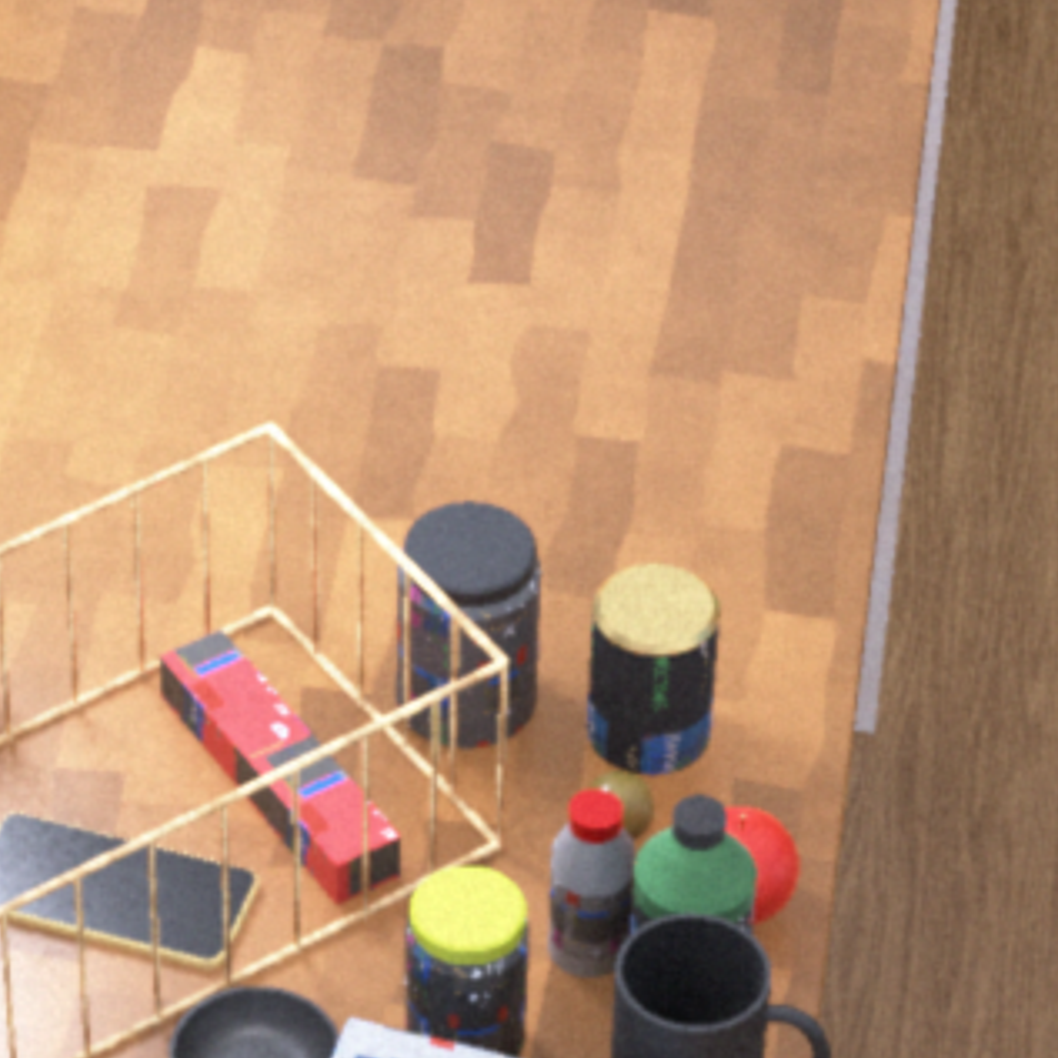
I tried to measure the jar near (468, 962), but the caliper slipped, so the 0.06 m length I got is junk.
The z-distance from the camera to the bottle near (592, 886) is 2.72 m.
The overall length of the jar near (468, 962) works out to 0.1 m.
